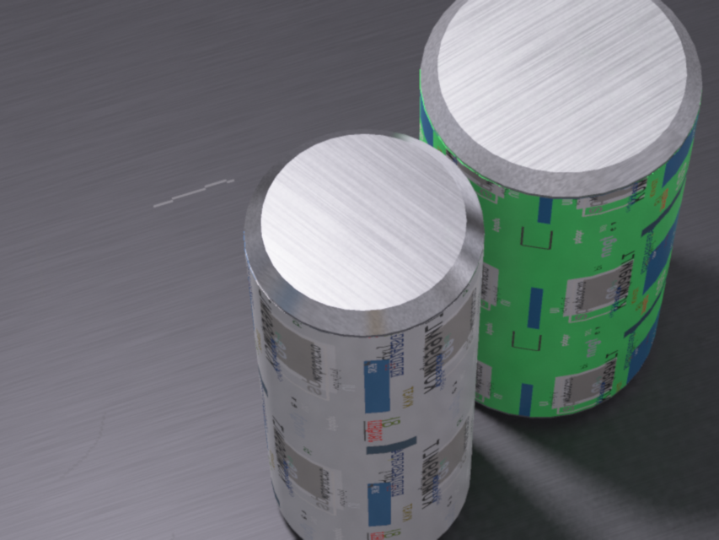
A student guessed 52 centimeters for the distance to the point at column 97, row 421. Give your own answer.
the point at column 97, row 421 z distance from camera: 64 centimeters
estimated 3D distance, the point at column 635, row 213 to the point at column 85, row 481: 17 centimeters
